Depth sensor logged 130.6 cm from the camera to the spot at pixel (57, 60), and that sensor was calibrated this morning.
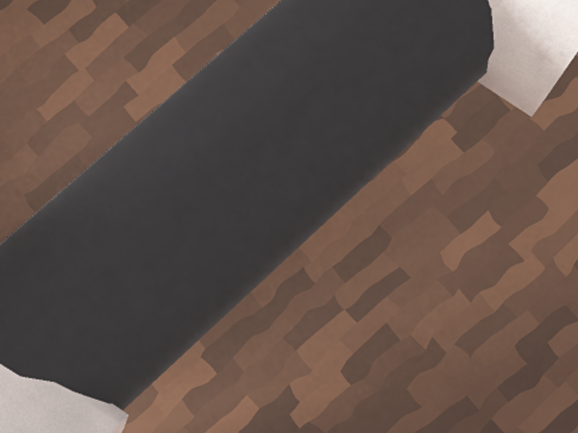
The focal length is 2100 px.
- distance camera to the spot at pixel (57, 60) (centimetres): 130.6
